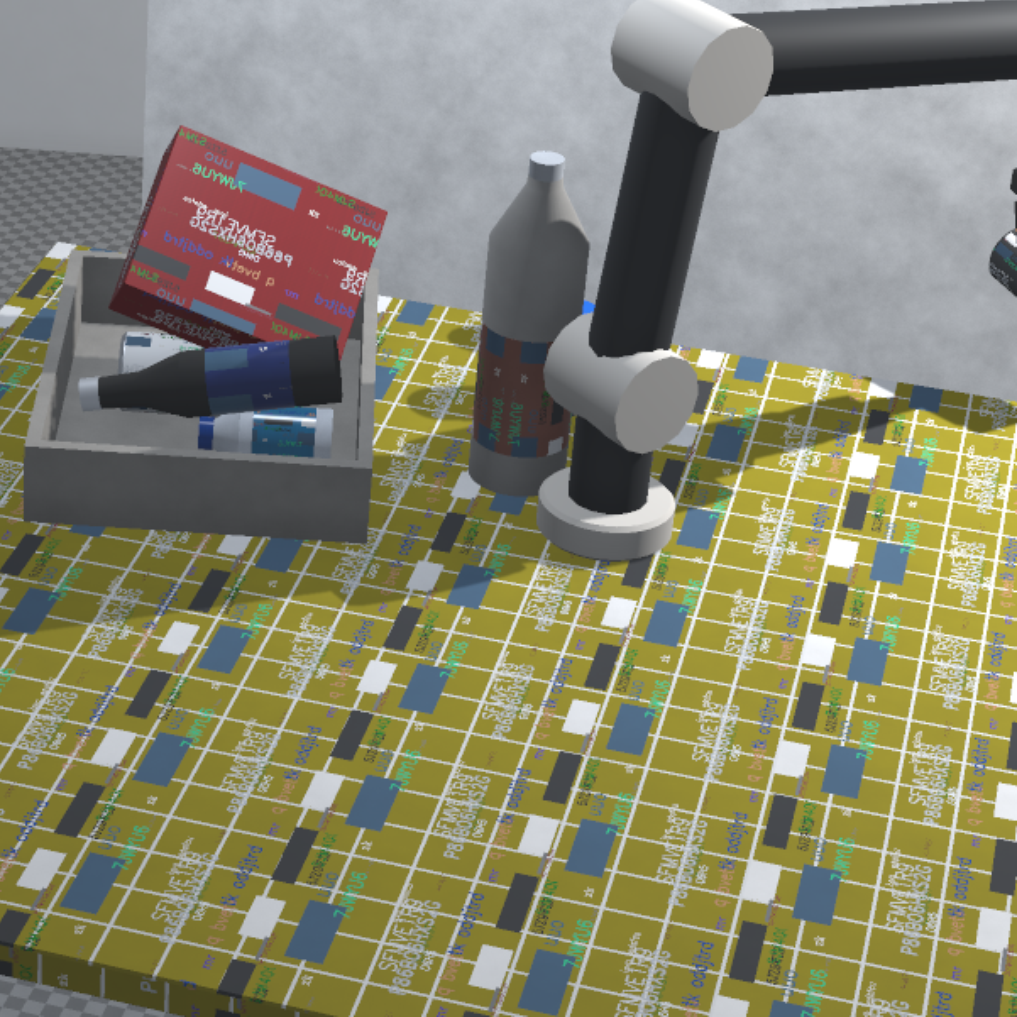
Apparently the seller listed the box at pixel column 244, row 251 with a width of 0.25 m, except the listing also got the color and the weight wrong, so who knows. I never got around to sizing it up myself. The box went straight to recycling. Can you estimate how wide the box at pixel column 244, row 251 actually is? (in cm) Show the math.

Distance from the camera ~ 283.5 cm
Edges: (140, 217), (360, 296)
Apparent span = sqrt((360 - 140)**2 + (296 - 217)**2) = 234 px
Focal length ~ 3130 px
Actual span = distance from the camera * apparent span / focal length = 283.5 * 234 / 3130 = 21.2 cm
